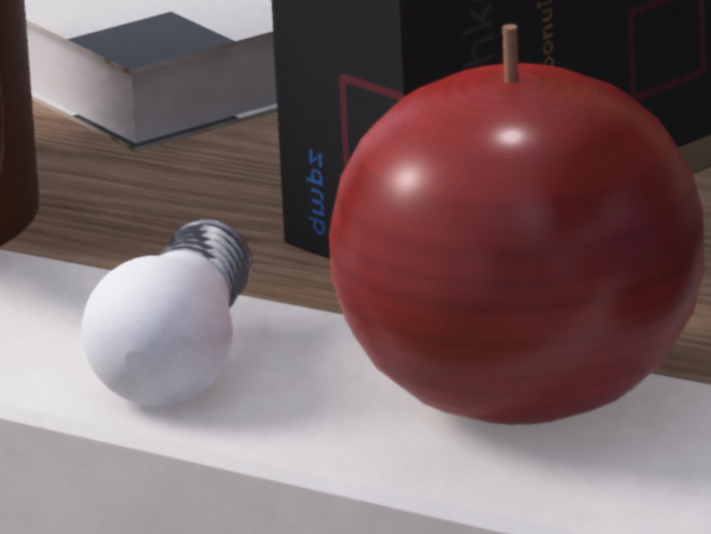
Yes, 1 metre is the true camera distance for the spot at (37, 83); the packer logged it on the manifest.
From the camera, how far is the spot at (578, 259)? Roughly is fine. That's 0.81 metres.
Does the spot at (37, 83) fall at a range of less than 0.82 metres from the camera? No
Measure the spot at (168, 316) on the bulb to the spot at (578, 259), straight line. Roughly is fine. It comes to 0.08 metres.
